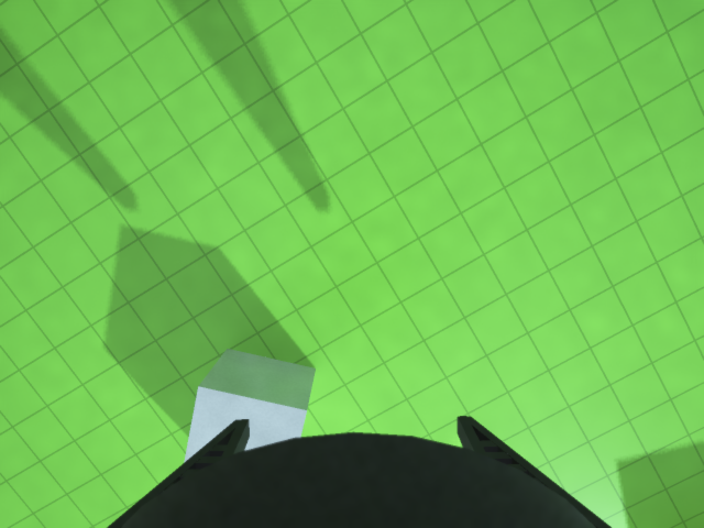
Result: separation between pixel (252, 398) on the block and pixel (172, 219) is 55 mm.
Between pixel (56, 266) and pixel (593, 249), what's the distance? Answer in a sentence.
Pixel (56, 266) and pixel (593, 249) are 153 mm apart.
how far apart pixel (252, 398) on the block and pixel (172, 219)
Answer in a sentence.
A straight line from pixel (252, 398) on the block to pixel (172, 219) would be 55 mm long.
